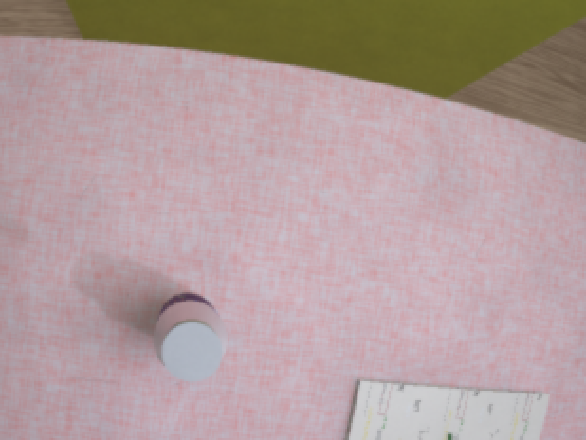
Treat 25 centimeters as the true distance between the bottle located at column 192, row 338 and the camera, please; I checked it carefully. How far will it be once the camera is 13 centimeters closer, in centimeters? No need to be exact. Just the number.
12
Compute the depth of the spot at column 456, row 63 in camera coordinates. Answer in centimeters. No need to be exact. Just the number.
104
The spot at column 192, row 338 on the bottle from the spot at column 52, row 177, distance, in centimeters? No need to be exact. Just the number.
20
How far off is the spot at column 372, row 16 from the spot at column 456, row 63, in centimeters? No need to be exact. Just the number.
25
